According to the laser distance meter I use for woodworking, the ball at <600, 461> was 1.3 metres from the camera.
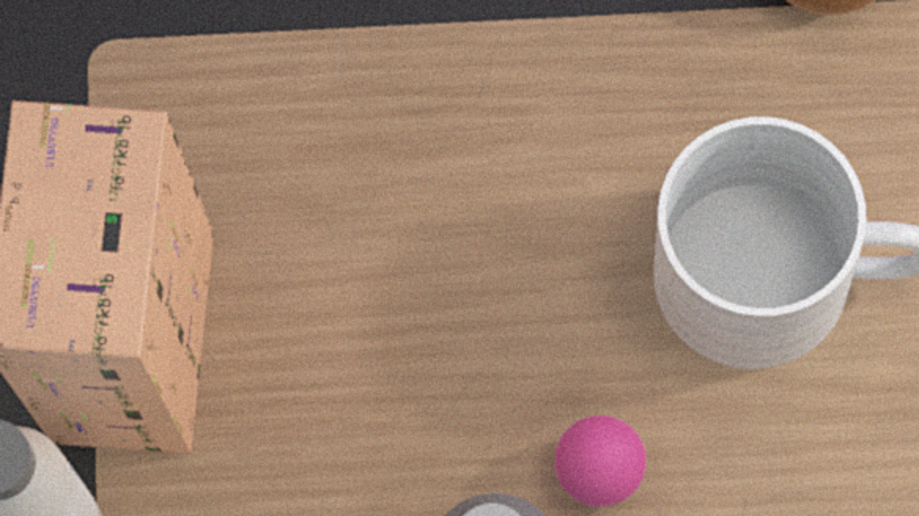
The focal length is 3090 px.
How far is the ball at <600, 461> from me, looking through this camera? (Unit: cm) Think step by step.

Depth = 130.0 cm, as given
So the depth is 130.0 cm.
